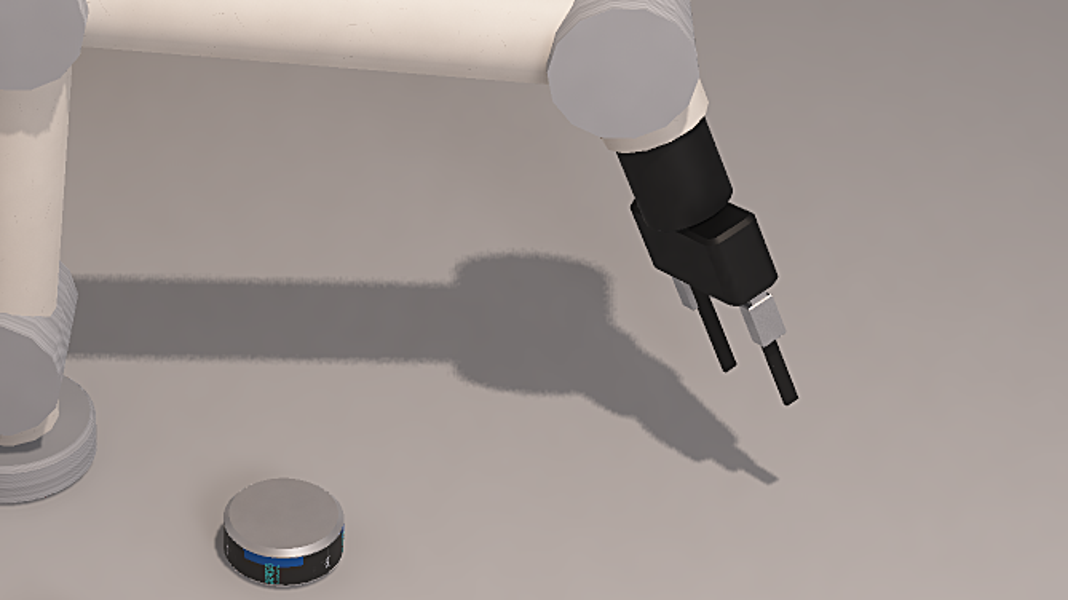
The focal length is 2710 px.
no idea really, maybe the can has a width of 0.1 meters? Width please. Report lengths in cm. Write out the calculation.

Distance from the camera ≈ 189.1 cm
Edges: (224, 532), (342, 532)
Span in pixels = 342 − 224 = 118 px
Physical span = distance from the camera × span in pixels ÷ focal length = 189.1 × 118 ÷ 2710 = 8.2 cm
